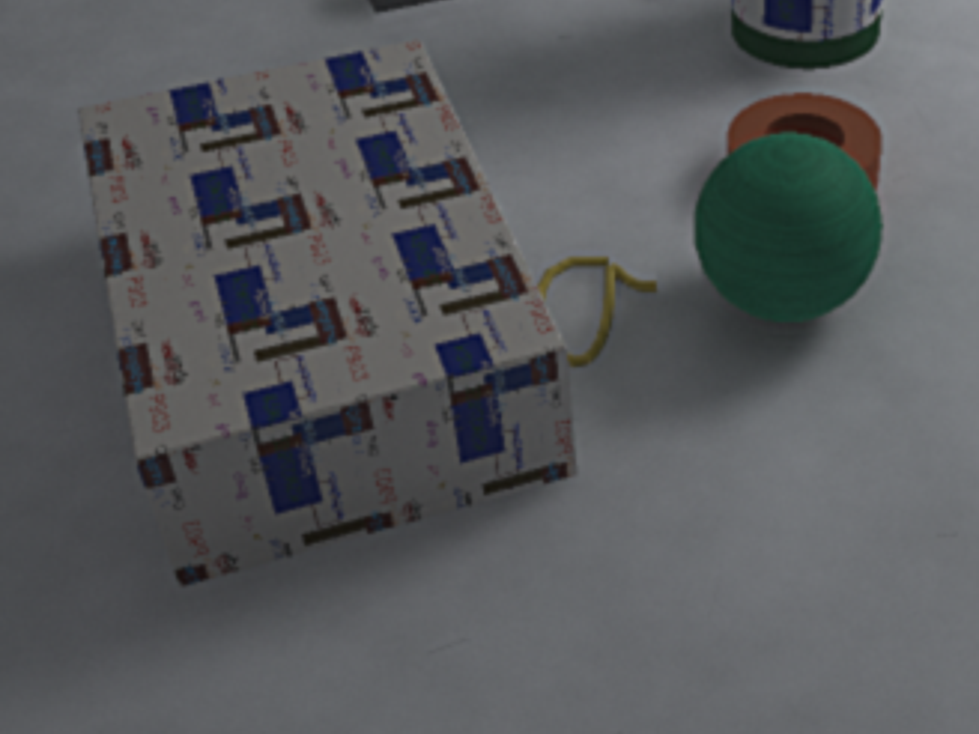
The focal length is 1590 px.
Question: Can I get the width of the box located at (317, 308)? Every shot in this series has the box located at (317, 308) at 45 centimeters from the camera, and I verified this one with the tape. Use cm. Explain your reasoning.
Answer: Distance from the camera: about 45.0 cm (from the question)
Edge pixels: (117, 351), (513, 240)
Apparent size = sqrt((513 - 117)^2 + (351 - 240)^2) = 411 px
Physical size = distance from the camera * apparent size / focal length = 45.0 * 411 / 1590 = 11.6 cm
